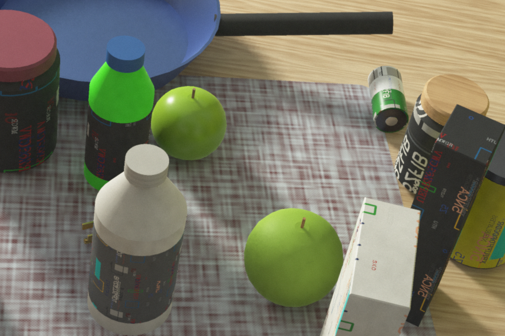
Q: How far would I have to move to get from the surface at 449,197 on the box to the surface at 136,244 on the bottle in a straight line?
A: My estimate is 22.7 cm.
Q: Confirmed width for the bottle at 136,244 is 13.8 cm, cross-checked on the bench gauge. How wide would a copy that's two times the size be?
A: That would be 27.6 cm.
